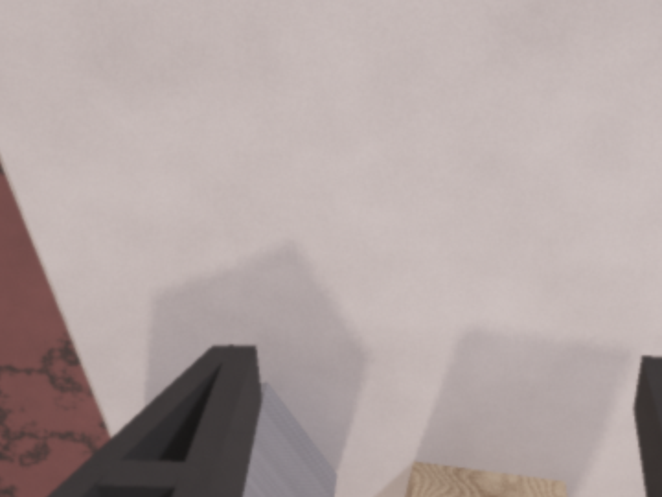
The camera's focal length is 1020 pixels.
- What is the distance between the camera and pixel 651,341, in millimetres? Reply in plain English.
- Pixel 651,341 is at a depth of 261mm.
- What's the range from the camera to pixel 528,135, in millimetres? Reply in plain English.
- Measured from the camera, pixel 528,135 is 228mm away.
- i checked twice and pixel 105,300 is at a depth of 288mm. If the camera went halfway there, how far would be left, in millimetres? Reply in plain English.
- That would be 144mm.
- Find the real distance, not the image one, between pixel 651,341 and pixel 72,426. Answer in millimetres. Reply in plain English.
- In the real scene, pixel 651,341 and pixel 72,426 are separated by 1266mm, point to point.
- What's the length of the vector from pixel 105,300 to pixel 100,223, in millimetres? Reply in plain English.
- The vector from pixel 105,300 to pixel 100,223 has a length of 26mm.
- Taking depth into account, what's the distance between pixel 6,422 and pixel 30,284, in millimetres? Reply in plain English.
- As the crow flies, pixel 6,422 to pixel 30,284 is 254mm.
